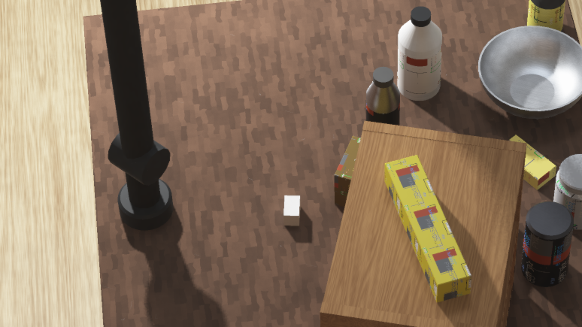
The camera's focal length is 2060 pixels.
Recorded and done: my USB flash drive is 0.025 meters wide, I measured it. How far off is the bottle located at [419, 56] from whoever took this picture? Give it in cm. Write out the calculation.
True span ~ 6.4 cm
Edges: (398, 53), (441, 53)
Span in pixels = 441 - 398 = 43 px
Depth = focal length * true span / span in pixels = 2060 * 6.4 / 43 = 306.6 cm
